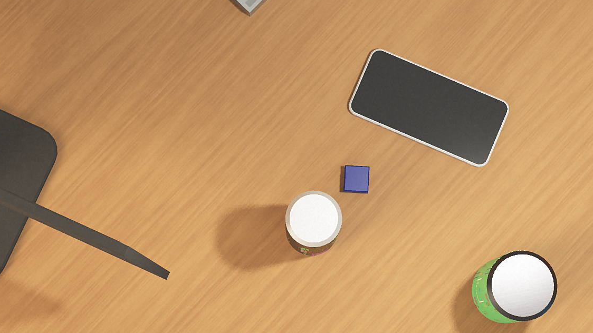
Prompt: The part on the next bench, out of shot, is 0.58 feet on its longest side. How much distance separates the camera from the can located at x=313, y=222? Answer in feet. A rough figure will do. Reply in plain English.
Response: Close to 4 feet.

